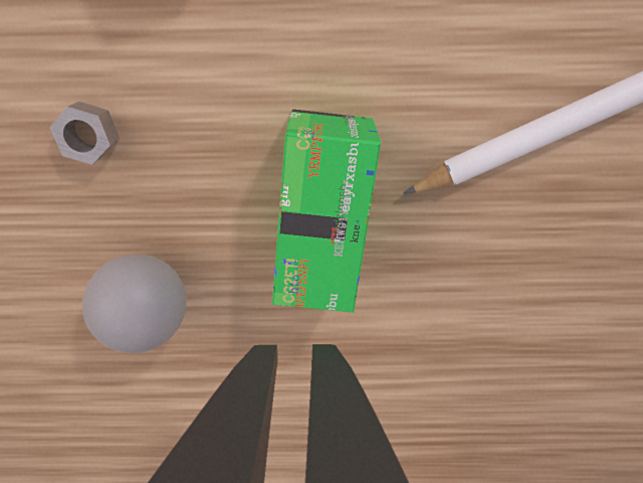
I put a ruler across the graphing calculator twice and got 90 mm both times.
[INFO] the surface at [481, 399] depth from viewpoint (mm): 259
